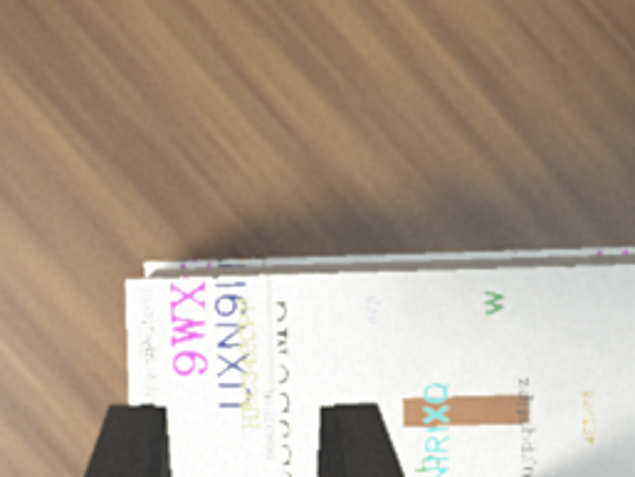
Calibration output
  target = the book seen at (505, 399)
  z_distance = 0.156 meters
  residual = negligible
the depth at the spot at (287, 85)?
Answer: The depth is 0.176 meters.
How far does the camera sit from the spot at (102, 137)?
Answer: The depth is 0.173 meters.
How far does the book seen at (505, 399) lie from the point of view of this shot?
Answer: 0.156 meters.
